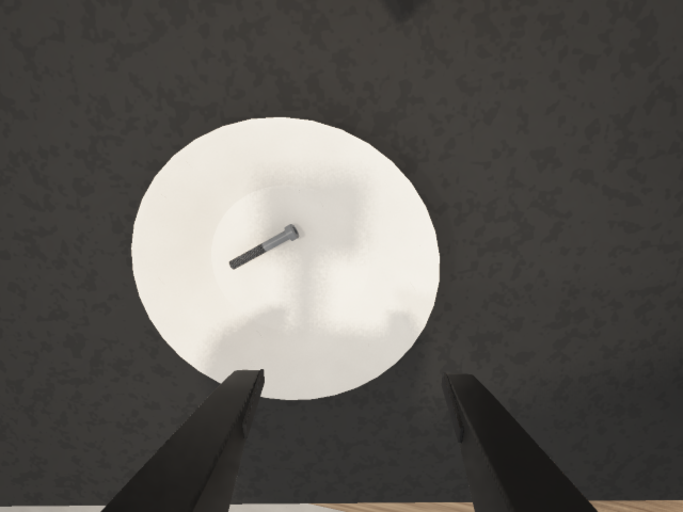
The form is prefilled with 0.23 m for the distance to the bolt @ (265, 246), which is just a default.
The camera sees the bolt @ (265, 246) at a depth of 0.21 m.
